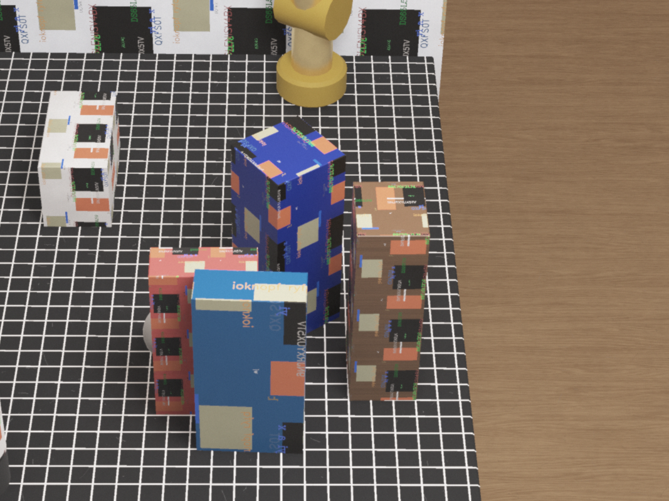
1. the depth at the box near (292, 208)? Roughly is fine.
5 ft
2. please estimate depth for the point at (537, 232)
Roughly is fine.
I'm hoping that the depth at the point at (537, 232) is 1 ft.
11 ft
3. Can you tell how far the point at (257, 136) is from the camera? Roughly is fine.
5 ft
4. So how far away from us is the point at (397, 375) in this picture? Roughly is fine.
5 ft
